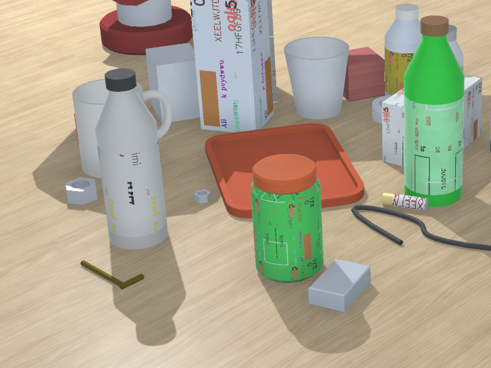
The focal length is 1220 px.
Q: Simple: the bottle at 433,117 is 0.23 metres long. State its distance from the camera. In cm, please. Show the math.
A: True size ~ 23.0 cm (as stated)
Endpoints: (434, 15), (434, 206)
Size in the image = 206 - 15 = 191 px
Depth = focal length * true size / size in the image = 1220 * 23.0 / 191 = 146.9 cm
